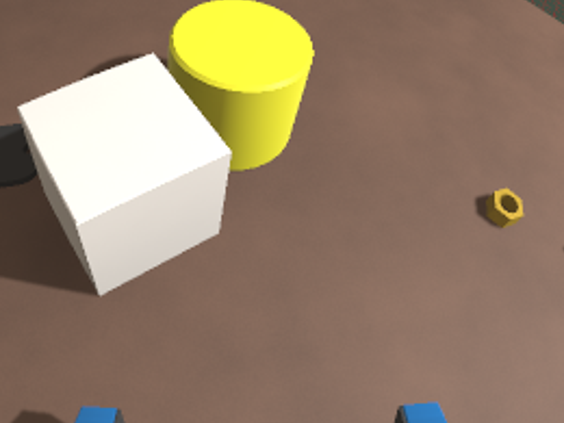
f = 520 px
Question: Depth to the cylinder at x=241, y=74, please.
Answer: 5.8 inches

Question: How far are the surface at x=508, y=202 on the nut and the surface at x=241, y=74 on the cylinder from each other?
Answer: 4.5 inches

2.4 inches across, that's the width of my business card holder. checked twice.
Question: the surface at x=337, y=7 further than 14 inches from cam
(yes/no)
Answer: no

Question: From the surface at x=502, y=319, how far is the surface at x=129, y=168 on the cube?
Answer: 5.1 inches

